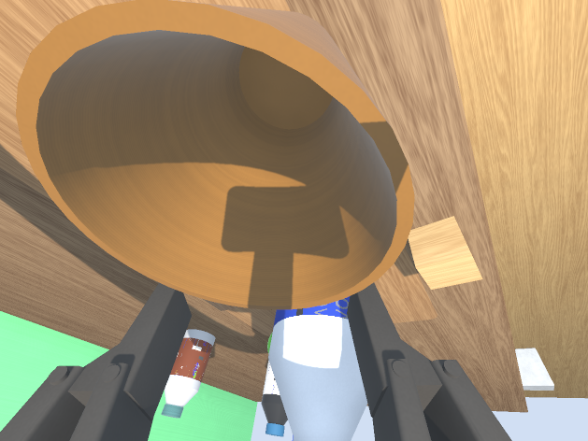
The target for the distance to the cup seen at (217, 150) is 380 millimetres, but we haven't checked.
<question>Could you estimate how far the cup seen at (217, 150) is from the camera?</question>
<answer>The cup seen at (217, 150) has a depth from the camera of 116 millimetres.</answer>
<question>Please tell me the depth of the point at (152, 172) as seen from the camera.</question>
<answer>The camera sees the point at (152, 172) at a depth of 84 millimetres.</answer>
